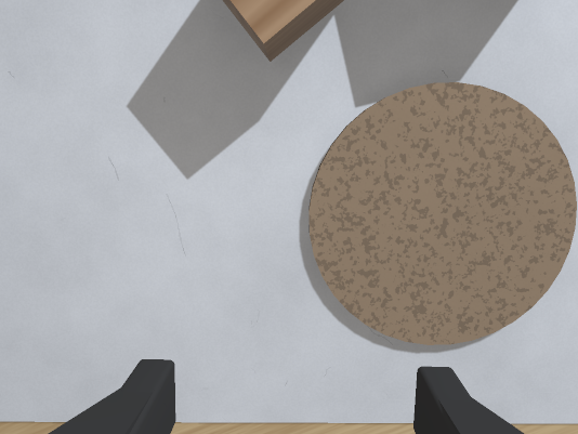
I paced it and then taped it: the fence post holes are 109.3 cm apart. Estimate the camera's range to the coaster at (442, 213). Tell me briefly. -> It's about 17 cm away.
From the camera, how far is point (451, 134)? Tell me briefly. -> Depth: 16.5 cm.
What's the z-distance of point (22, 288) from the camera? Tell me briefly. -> About 18.2 cm.
